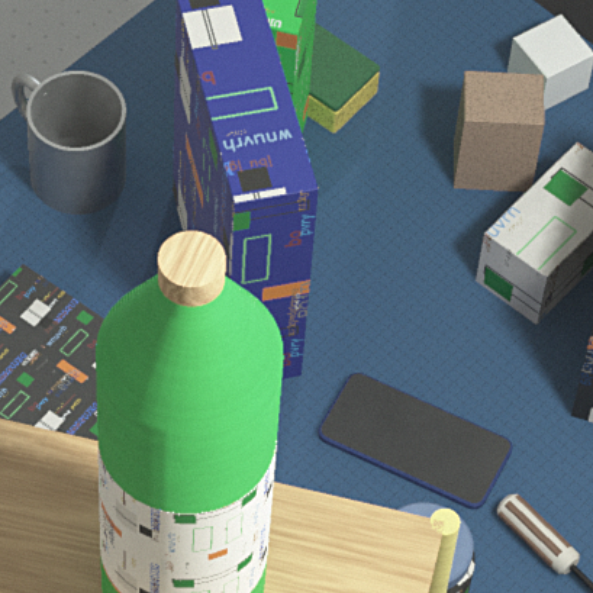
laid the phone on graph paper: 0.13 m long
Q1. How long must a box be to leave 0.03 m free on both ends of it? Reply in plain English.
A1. It works out to 0.19 m.

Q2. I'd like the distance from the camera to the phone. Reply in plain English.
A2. Depth: 2.06 m.

